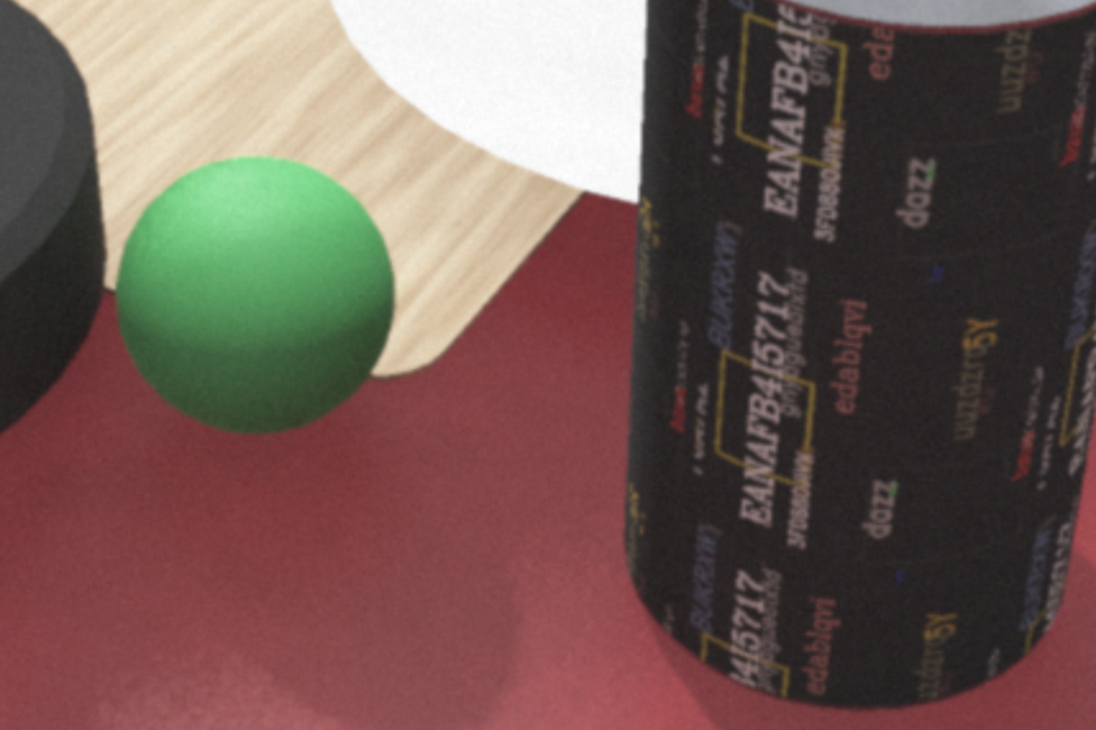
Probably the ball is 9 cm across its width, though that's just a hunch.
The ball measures 4.2 cm across.
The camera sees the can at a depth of 35.2 cm.
